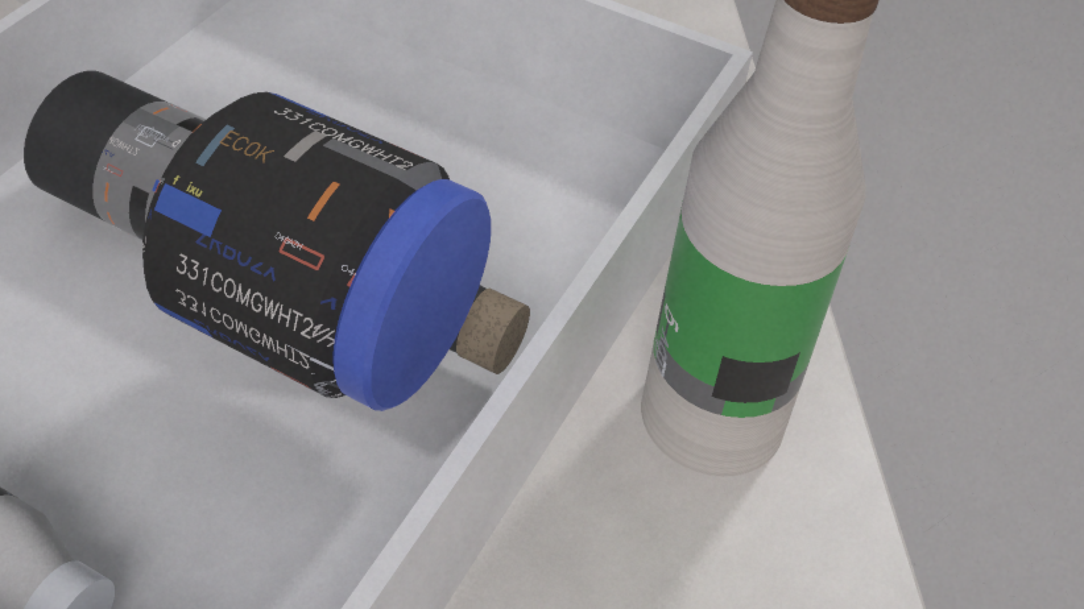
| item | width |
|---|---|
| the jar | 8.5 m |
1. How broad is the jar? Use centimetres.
8.5 m can't be right. It looks like about 8.5 cm.
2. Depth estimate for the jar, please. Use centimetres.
Looks like 39.7 cm.
